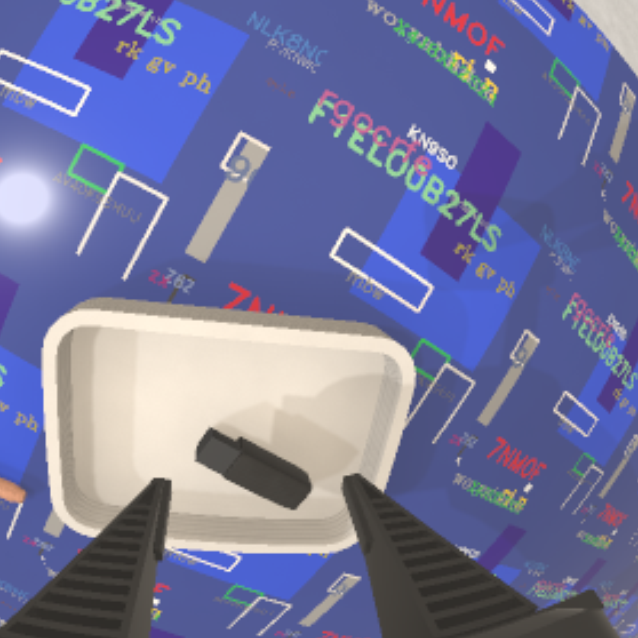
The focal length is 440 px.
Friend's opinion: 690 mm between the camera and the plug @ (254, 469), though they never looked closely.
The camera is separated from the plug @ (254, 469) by 180 mm.
